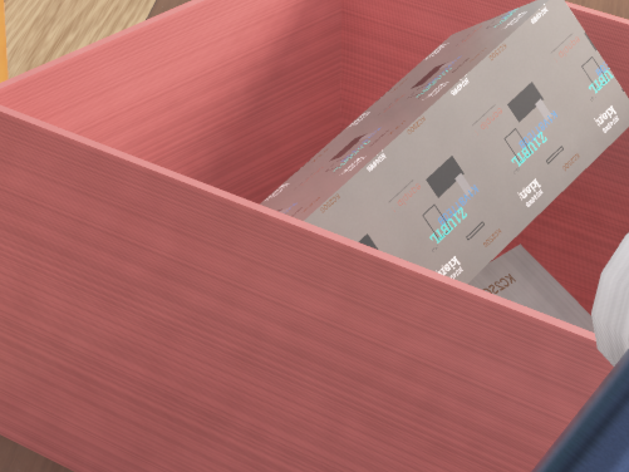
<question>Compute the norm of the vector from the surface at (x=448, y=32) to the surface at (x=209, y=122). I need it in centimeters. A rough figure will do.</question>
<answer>13</answer>
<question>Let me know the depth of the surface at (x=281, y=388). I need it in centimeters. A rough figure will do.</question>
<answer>104</answer>
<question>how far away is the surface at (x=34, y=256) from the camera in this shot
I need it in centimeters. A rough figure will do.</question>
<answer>111</answer>
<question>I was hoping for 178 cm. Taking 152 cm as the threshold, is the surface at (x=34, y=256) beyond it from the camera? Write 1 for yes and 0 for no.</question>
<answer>0</answer>
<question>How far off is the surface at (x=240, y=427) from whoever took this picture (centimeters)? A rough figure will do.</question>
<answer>106</answer>
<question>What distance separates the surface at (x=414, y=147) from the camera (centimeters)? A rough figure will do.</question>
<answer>107</answer>
